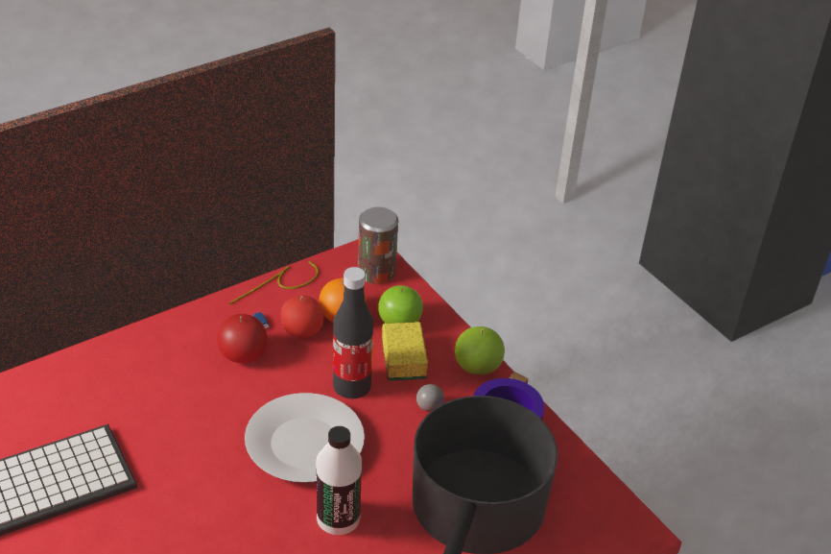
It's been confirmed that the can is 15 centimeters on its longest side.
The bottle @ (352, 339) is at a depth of 215 centimeters.
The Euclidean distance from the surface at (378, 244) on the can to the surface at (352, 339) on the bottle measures 31 centimeters.
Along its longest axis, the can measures 15 centimeters.
